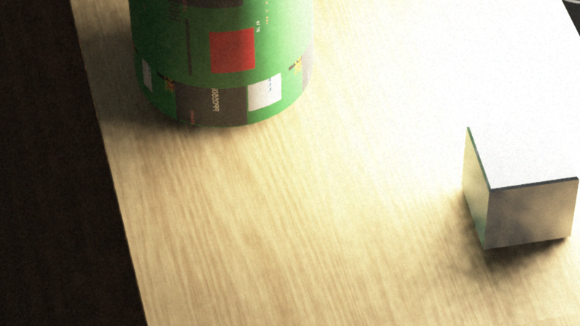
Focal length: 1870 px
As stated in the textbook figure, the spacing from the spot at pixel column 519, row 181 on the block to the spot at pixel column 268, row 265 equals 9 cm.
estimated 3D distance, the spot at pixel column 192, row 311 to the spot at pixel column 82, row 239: 16 cm
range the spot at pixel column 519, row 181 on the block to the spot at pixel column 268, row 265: 9 cm
